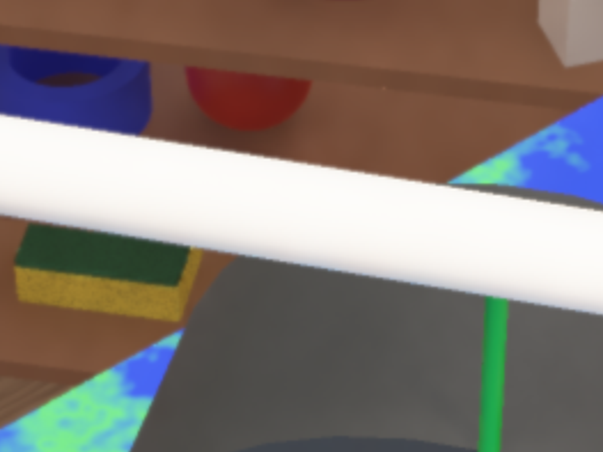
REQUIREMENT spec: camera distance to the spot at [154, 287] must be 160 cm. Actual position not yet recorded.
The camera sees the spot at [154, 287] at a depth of 192 cm.
